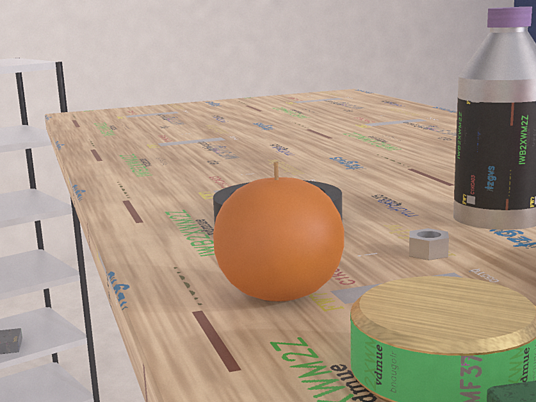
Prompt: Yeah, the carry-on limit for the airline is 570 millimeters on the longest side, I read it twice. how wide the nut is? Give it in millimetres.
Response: Something like 25 millimeters.

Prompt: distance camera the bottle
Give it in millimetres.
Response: The bottle sits about 557 millimeters away.

